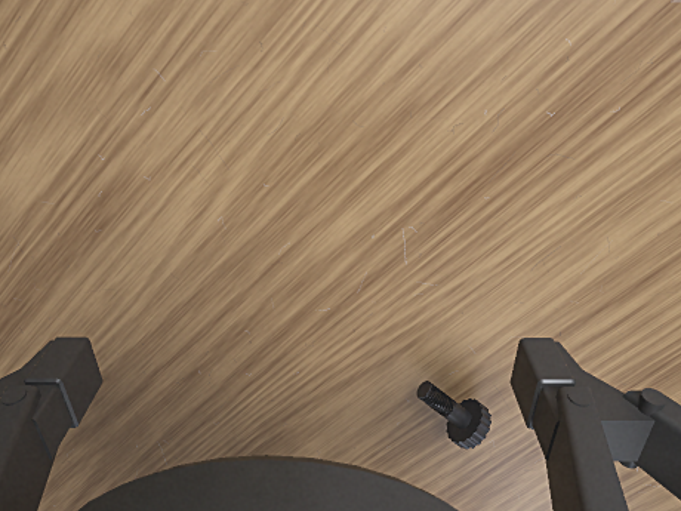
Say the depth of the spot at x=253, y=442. 23.1 centimeters
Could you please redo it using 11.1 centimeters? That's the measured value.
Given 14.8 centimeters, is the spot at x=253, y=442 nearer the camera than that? Yes
